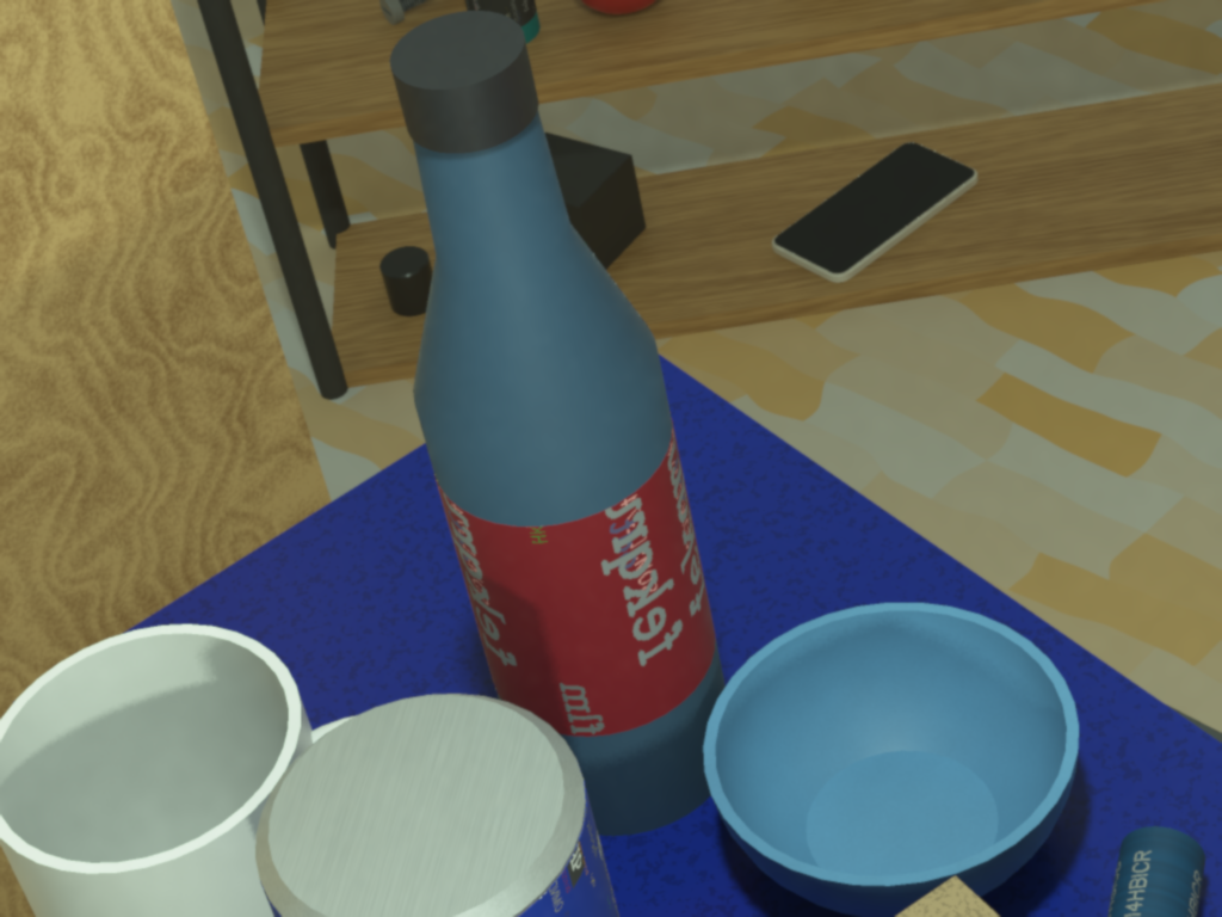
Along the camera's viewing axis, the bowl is 720 mm out.
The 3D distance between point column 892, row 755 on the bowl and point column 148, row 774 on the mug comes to 196 mm.
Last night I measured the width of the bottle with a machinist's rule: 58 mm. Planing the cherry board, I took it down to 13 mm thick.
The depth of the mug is 707 mm.
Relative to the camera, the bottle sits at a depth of 626 mm.
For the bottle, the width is 58 mm.
